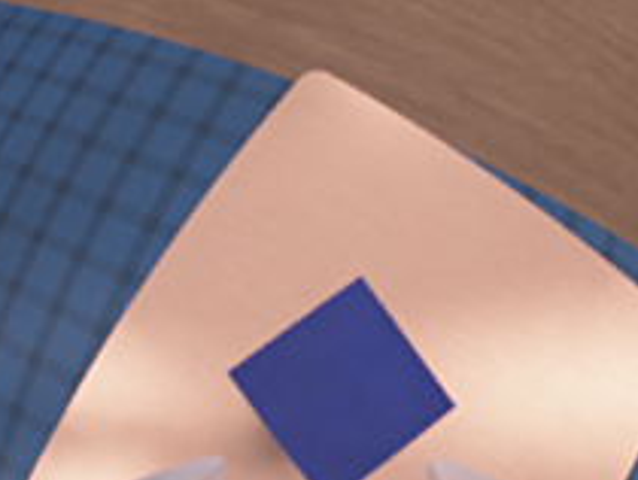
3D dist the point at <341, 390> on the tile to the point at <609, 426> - 8.1 inches
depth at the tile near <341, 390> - 12.3 inches
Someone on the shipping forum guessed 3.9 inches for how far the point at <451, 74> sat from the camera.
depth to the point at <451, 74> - 44.6 inches
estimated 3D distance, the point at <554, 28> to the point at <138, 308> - 51.6 inches
